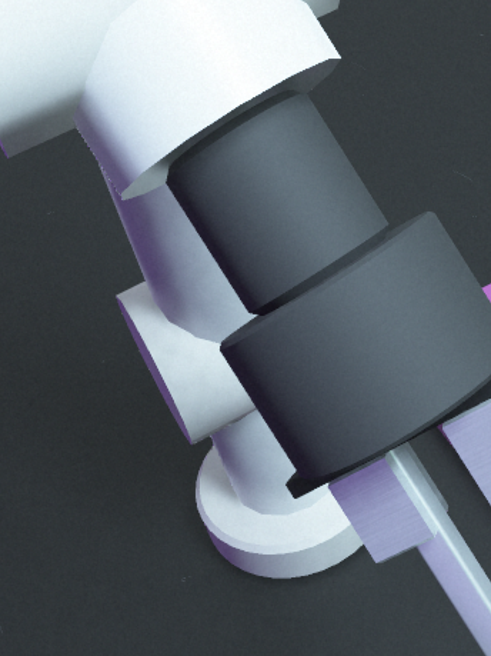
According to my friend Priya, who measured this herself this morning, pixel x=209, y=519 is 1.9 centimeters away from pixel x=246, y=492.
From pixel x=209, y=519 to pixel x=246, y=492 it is 1.9 centimeters.
